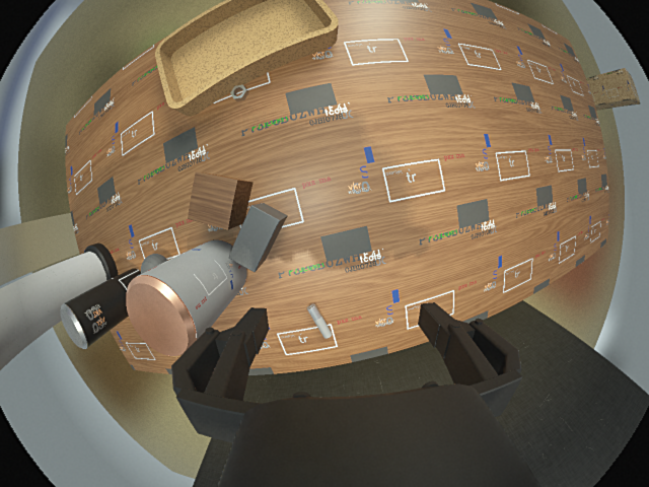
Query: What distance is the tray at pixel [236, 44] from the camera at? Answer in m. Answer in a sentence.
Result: The camera is 0.175 m from the tray at pixel [236, 44].
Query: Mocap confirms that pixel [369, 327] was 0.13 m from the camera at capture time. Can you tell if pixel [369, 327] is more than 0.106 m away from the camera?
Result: yes
